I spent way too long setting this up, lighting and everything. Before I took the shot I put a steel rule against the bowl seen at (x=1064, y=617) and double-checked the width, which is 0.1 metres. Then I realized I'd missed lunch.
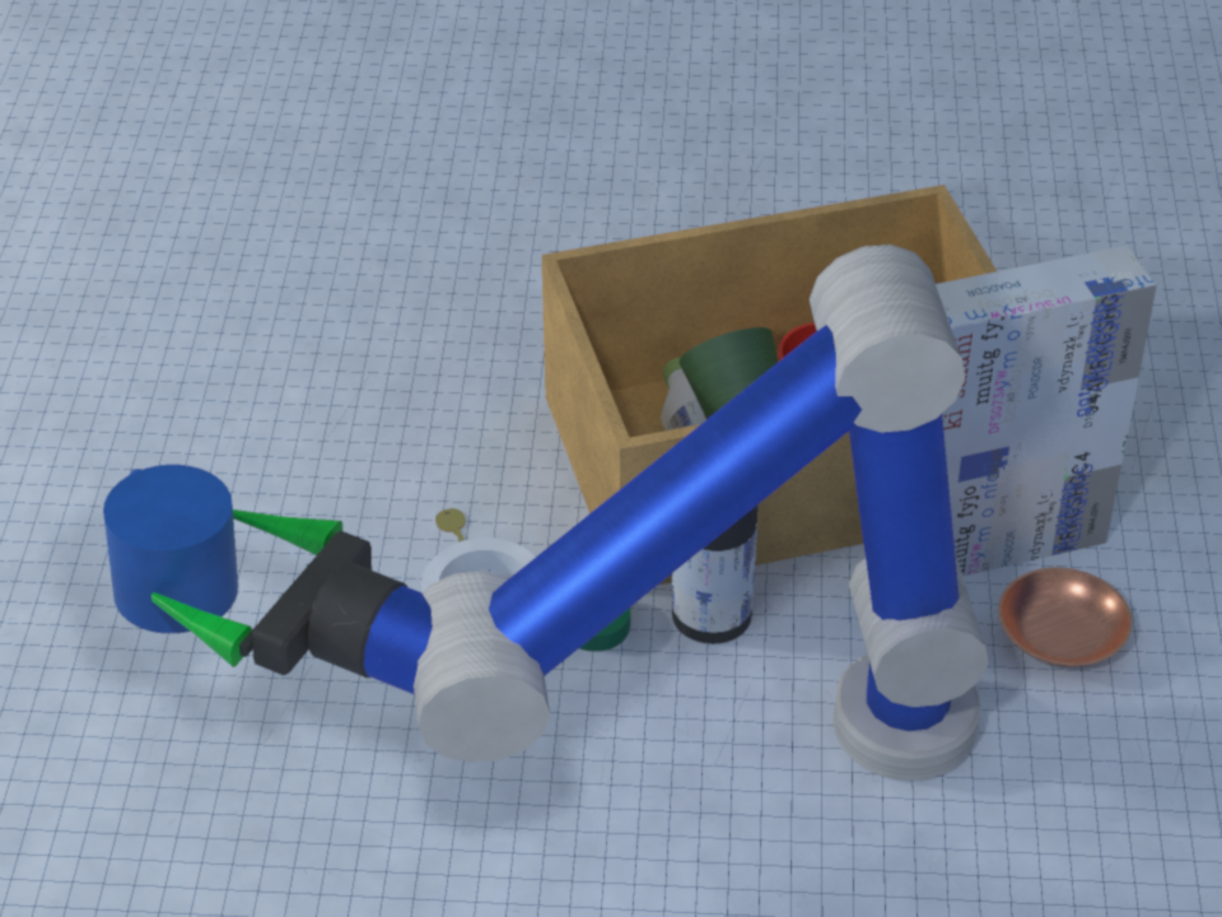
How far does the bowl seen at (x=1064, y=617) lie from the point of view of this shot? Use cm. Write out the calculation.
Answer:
Physical size = 10.0 cm (given)
Edges: (998, 611), (1132, 623)
Apparent size = √((1132 − 998)² + (623 − 611)²) = 135 px
Focal length ≈ 2450 px
Depth = focal length × physical size / apparent size = 2450 × 10.0 / 135 = 181.5 cm
